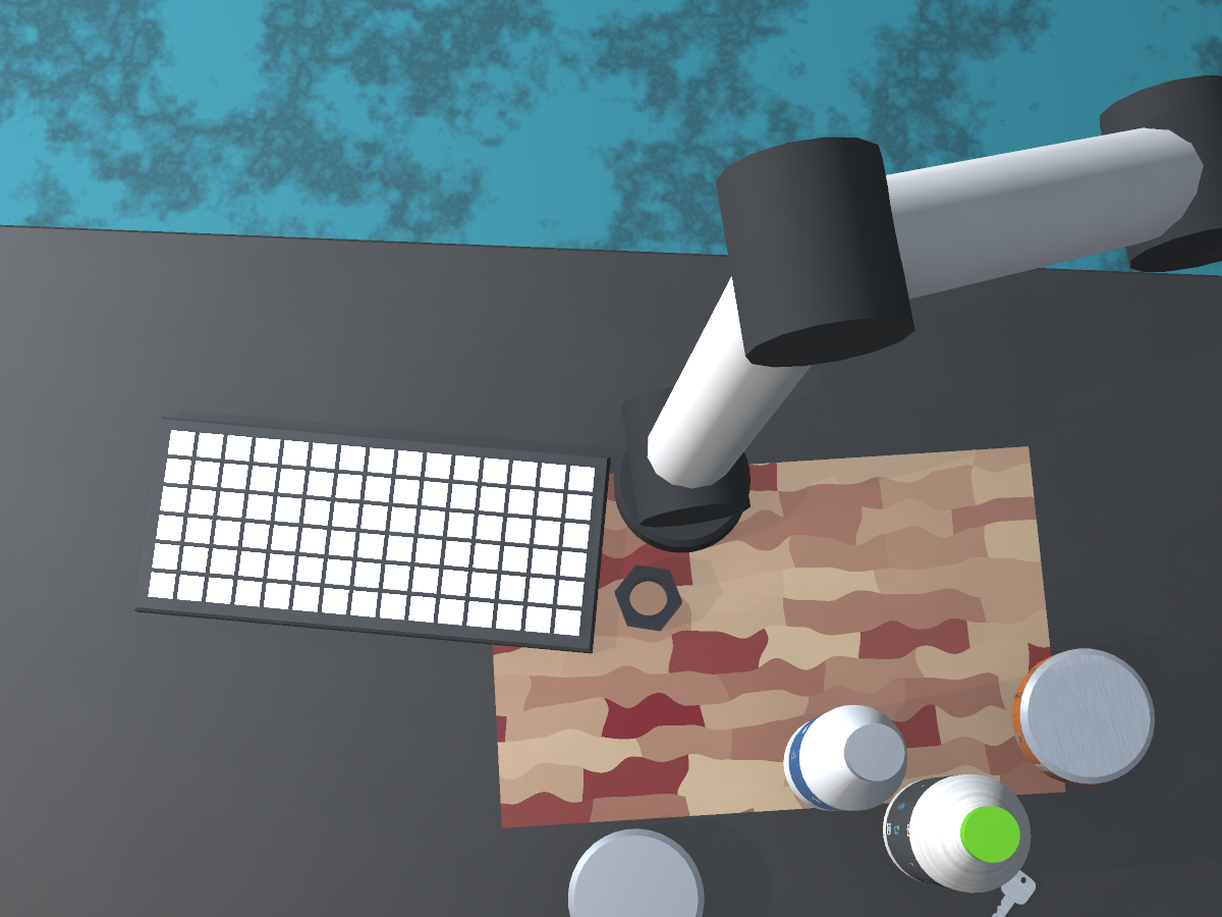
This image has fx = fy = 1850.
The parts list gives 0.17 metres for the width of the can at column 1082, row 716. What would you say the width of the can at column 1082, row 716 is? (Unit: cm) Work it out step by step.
True size = 17.0 cm (as stated)
No estimate is needed, so the answer is 17.0 cm.
